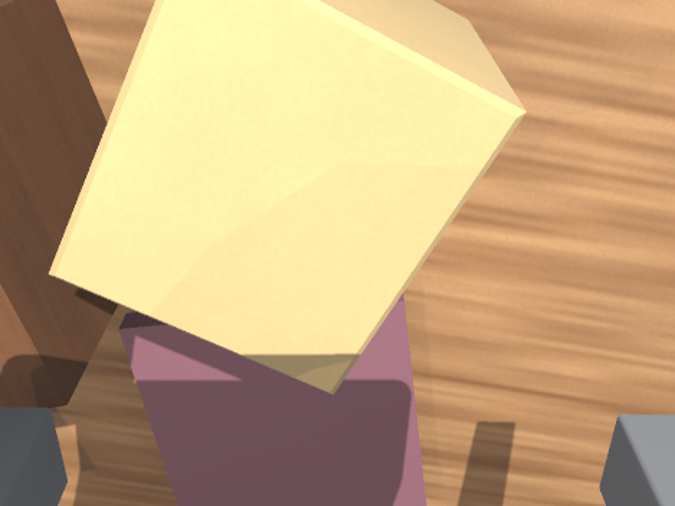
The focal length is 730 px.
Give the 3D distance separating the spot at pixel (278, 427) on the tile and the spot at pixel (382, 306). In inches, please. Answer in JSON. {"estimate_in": 3.5}
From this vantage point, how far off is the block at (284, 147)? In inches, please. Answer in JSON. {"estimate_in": 3.7}
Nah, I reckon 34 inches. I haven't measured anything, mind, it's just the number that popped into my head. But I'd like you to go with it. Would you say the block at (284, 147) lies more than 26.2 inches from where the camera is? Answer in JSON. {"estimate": false}
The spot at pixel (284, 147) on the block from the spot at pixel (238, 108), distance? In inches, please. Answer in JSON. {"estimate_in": 0.3}
